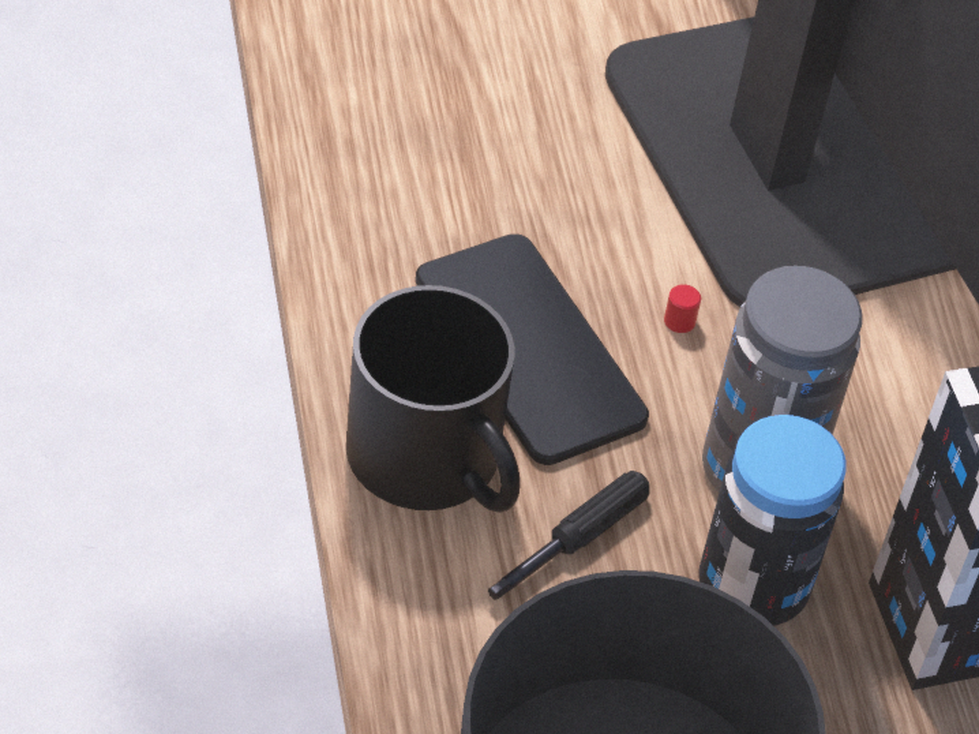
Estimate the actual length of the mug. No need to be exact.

12 cm

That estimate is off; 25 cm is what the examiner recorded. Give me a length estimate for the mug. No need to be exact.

25 cm

